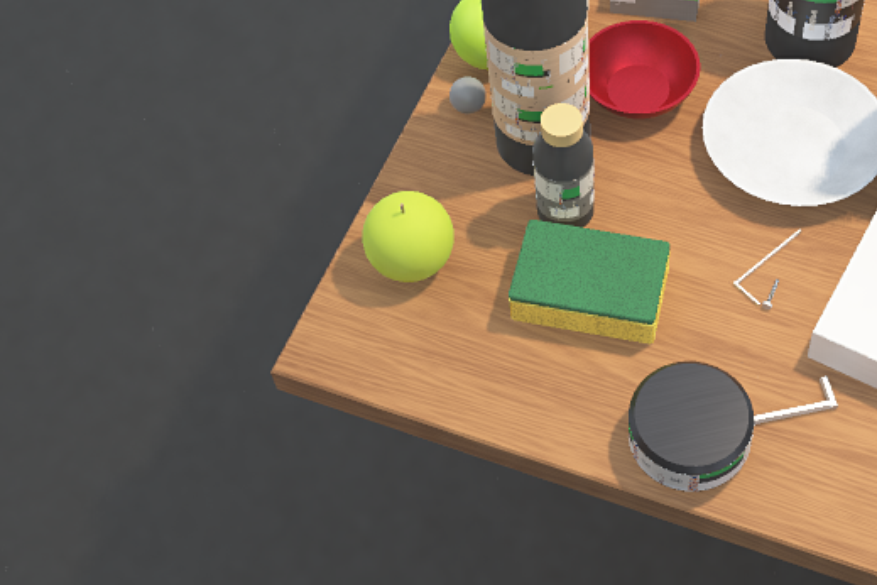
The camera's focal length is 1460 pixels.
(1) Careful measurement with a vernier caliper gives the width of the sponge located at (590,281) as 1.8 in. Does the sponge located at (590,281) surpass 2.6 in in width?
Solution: No.
